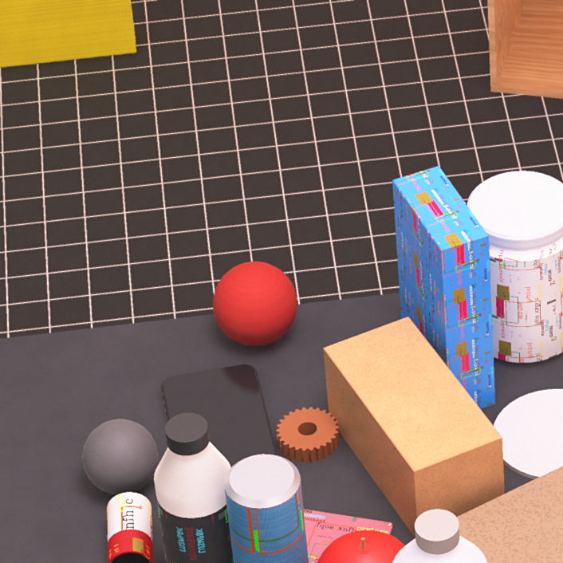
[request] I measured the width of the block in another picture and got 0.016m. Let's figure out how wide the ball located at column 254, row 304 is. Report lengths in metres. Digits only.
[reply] 0.07
